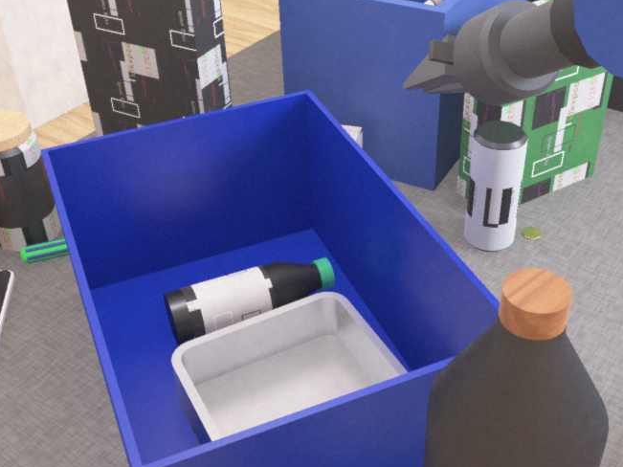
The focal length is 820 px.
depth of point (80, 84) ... 271.3cm
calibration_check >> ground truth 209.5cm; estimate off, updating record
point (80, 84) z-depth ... 209.5cm
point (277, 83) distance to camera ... 92.3cm
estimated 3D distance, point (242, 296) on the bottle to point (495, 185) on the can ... 21.1cm
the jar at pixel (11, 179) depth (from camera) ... 64.9cm
